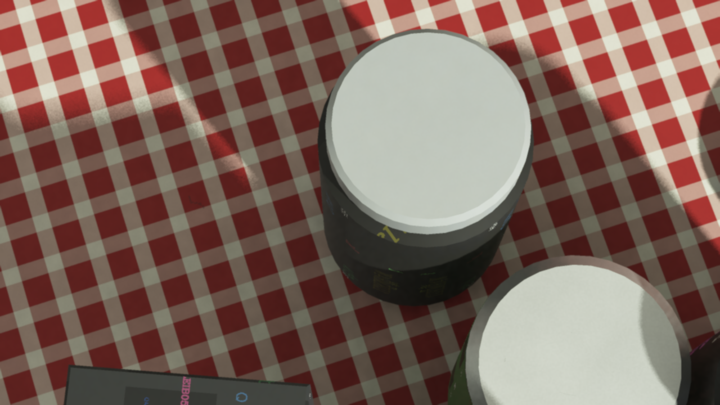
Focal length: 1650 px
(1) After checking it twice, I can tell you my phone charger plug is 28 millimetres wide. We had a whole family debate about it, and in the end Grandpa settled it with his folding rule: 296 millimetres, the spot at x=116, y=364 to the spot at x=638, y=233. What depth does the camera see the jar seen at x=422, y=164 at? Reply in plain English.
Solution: The range from the camera to the jar seen at x=422, y=164 is 725 millimetres.
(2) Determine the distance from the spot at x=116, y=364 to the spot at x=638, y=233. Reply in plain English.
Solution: The Euclidean distance from the spot at x=116, y=364 to the spot at x=638, y=233 measures 296 millimetres.
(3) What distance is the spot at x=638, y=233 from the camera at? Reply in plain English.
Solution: Along the camera's viewing axis, the spot at x=638, y=233 is 916 millimetres out.
